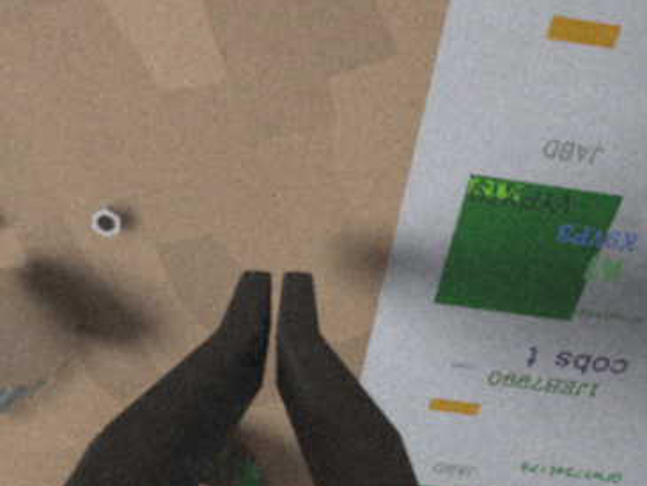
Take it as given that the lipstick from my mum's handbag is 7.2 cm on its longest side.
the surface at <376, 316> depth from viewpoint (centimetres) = 18.2
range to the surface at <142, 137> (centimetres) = 14.6
